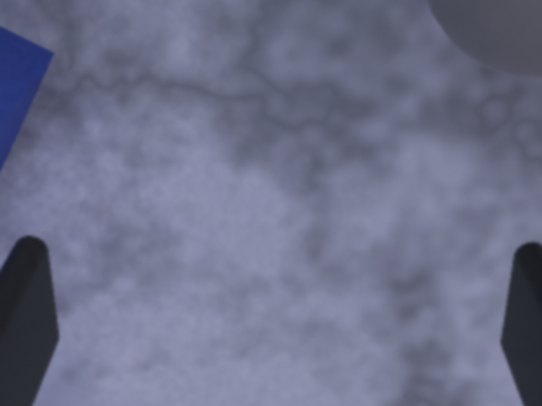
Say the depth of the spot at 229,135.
18.3 centimeters.
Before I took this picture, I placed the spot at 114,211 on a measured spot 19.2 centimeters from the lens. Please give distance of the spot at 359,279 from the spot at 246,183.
3.7 centimeters.
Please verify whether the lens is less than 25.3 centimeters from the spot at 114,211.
Yes.
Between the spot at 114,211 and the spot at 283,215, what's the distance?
3.8 centimeters.
